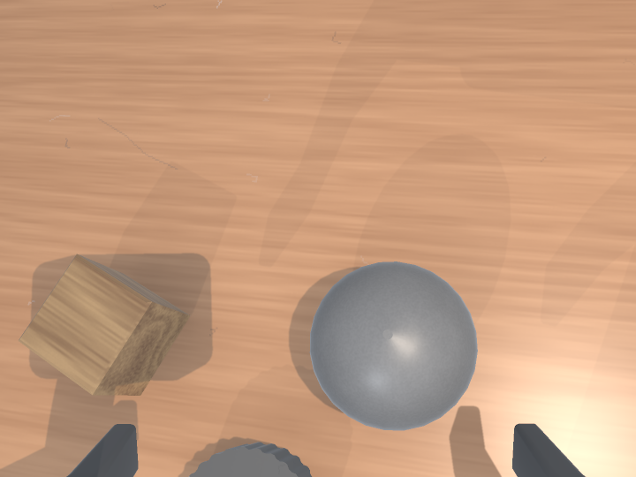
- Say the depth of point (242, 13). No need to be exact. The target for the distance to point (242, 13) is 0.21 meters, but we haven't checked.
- approximately 0.26 meters
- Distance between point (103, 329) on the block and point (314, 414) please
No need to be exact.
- approximately 0.08 meters
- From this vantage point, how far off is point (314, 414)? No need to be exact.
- approximately 0.2 meters
